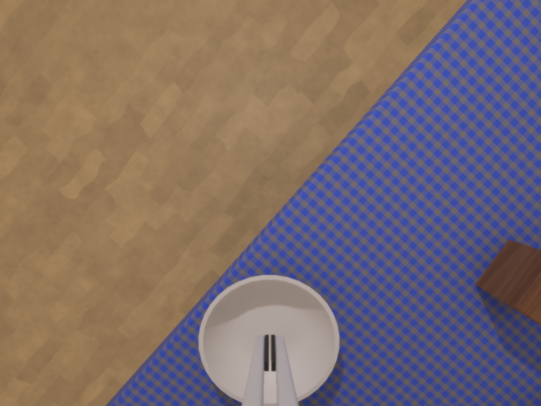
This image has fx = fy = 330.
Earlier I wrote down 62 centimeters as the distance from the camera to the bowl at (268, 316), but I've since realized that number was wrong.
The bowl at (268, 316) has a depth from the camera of 24.3 centimeters.
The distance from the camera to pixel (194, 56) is 95.6 centimeters.
